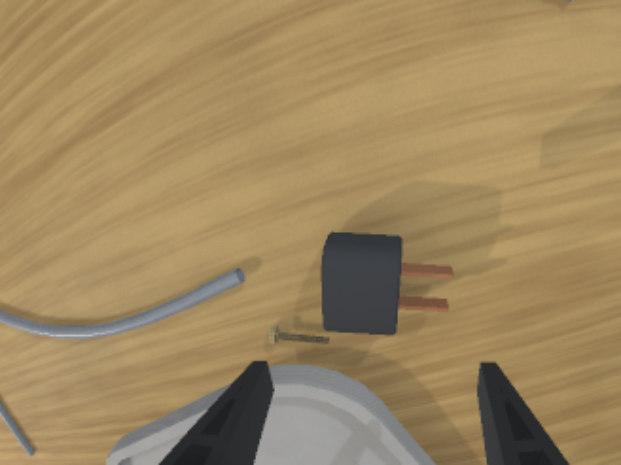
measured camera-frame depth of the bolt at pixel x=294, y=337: 167 millimetres.
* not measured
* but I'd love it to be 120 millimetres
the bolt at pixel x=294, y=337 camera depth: 167 millimetres.
